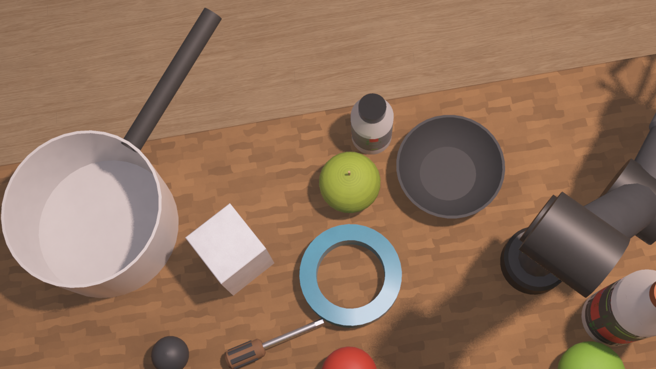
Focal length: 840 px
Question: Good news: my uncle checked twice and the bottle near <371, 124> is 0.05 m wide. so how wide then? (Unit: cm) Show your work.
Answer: Physical size: about 5.0 cm, as given
There's nothing to calculate: the width is 5.0 cm.
